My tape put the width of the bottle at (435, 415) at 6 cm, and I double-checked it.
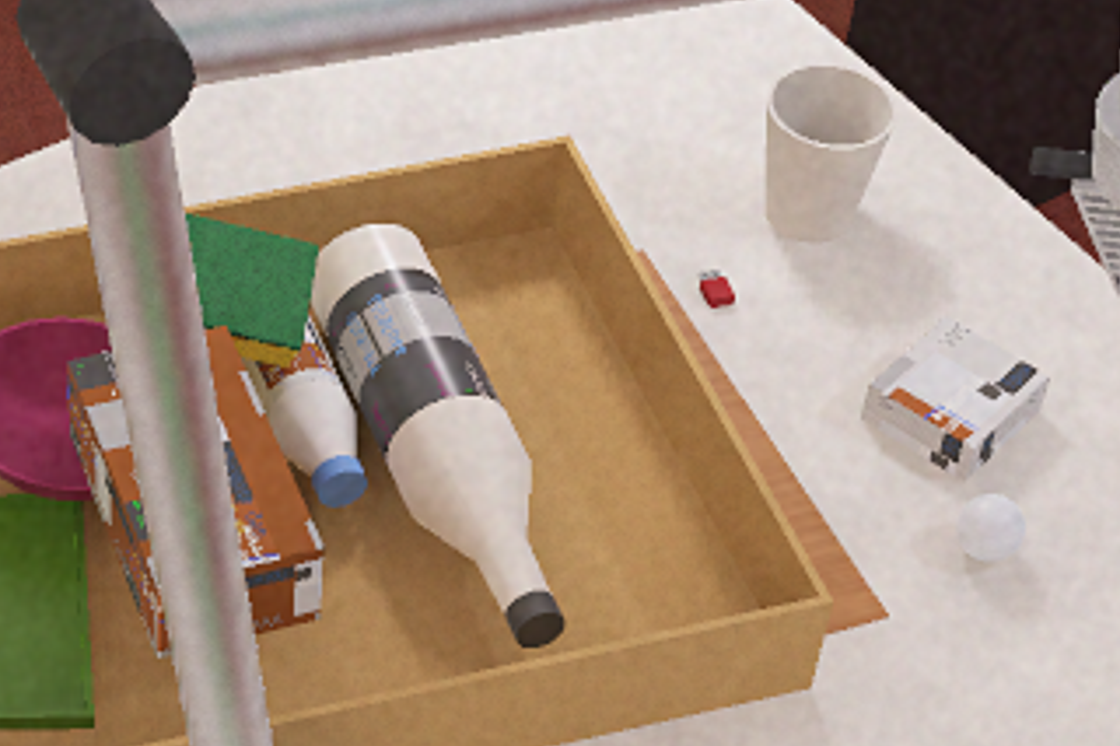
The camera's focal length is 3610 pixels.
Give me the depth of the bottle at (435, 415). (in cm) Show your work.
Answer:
Real size = 6.0 cm (given)
Endpoints: (388, 467), (501, 411)
Size in pixels = √((501 - 388)² + (467 - 411)²) = 126 px
Distance = focal length · real size / size in pixels = 3610 · 6.0 / 126 = 171.9 cm
